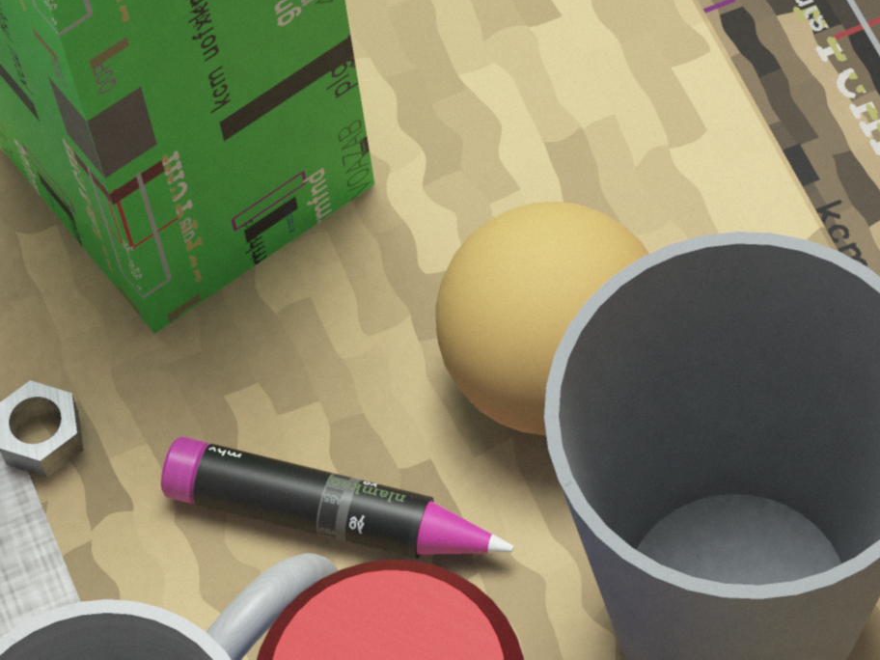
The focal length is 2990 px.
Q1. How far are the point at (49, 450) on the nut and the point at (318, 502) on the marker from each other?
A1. 6.8 centimetres

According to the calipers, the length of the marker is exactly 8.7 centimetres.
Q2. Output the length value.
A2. 8.7 centimetres

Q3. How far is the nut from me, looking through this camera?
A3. 72.9 centimetres

